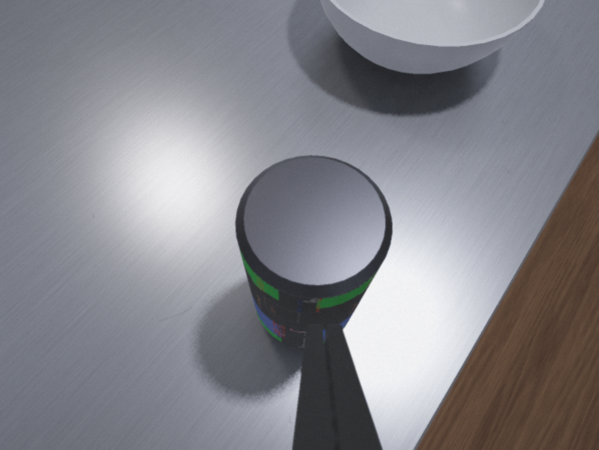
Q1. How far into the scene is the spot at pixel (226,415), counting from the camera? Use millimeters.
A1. 253

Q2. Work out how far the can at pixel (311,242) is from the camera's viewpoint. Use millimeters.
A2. 169

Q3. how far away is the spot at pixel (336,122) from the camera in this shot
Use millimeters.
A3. 348

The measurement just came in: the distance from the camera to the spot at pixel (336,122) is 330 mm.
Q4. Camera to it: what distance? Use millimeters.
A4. 330

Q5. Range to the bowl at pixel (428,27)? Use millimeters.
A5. 372

